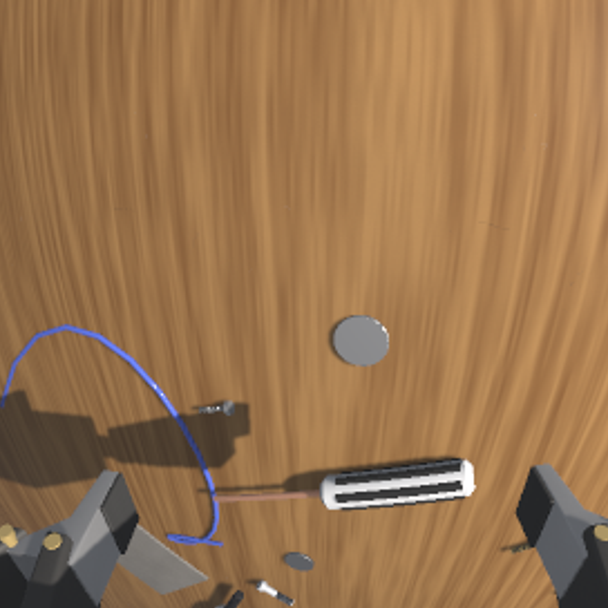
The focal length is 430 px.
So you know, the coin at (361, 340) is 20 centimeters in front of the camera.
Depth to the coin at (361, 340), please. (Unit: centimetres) 20 centimeters
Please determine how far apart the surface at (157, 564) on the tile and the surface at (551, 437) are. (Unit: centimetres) 36.4 centimeters
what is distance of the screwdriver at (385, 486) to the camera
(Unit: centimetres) 21.1 centimeters
